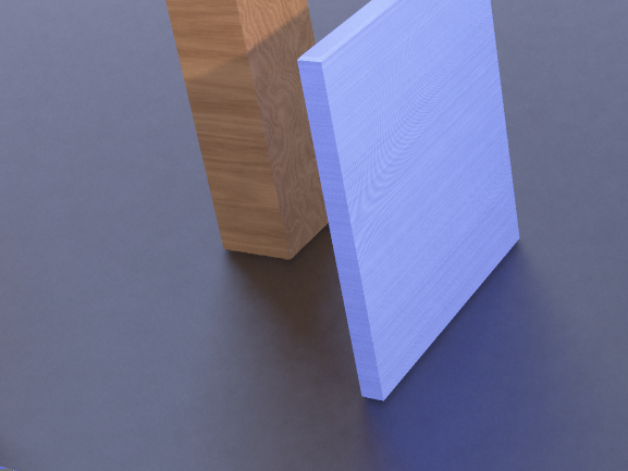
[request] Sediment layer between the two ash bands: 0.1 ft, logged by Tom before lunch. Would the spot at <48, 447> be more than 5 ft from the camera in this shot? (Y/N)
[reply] Y.
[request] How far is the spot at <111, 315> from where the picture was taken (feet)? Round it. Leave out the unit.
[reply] 8
